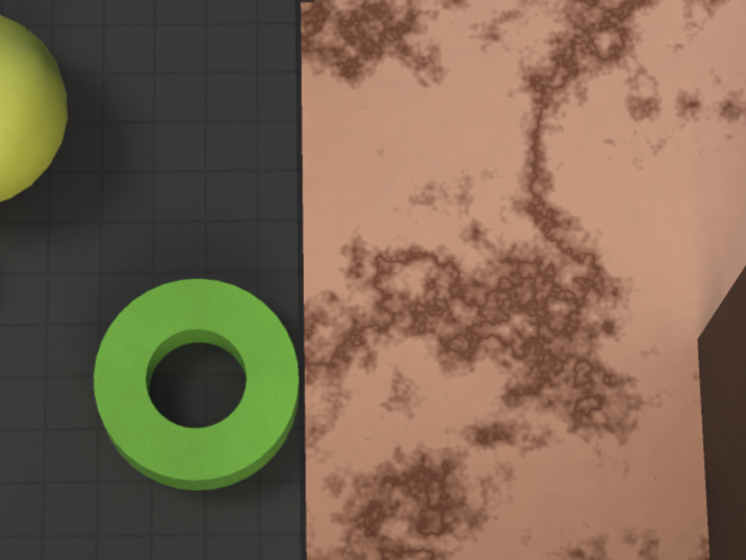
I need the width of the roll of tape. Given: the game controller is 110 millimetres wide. 64 millimetres
